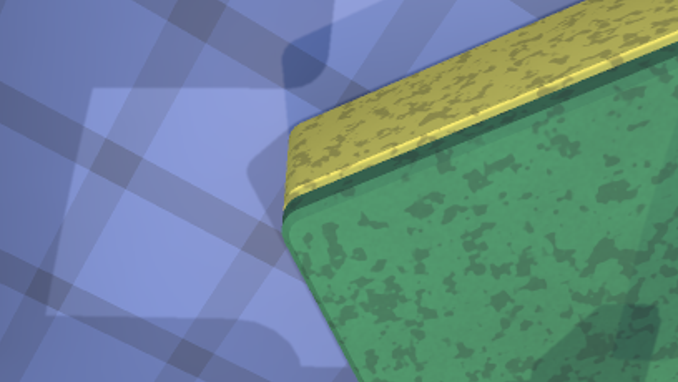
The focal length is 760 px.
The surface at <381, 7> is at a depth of 12.1 centimeters.
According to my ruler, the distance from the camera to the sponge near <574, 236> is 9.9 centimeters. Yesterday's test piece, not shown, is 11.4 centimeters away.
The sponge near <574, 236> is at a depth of 9.9 centimeters.
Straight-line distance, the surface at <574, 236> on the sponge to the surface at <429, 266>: 1.9 centimeters.
